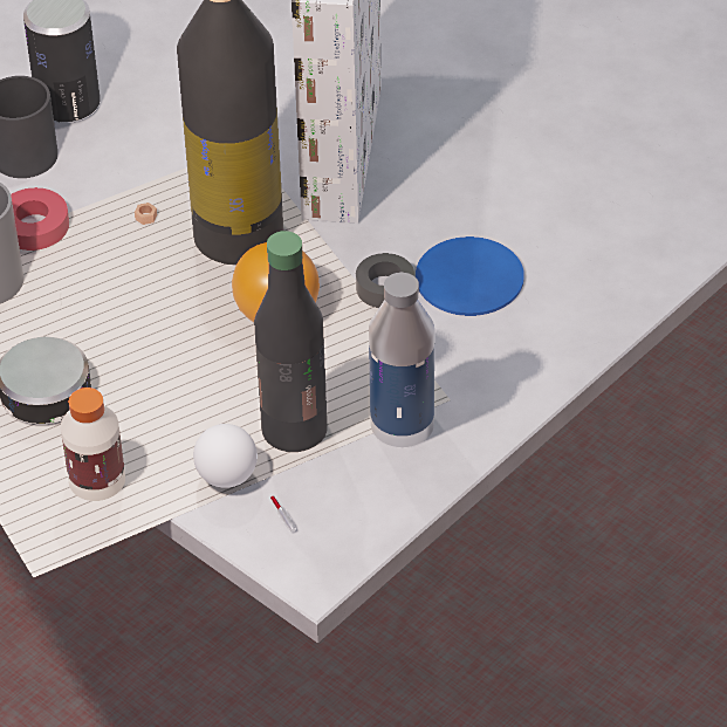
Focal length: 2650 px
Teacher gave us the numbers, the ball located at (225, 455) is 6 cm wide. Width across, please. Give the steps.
Real span ≈ 6.0 cm, as given
So the width is 6.0 cm.
